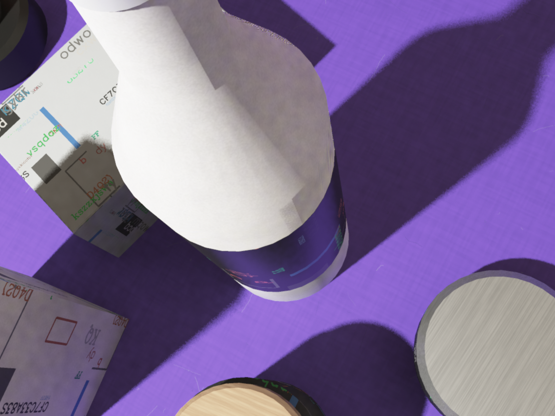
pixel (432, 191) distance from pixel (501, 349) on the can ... 10 cm
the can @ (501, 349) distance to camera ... 35 cm
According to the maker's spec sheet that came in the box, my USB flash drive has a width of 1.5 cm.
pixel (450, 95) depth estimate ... 43 cm
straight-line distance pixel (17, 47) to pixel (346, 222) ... 24 cm
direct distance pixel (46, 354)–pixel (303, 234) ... 14 cm
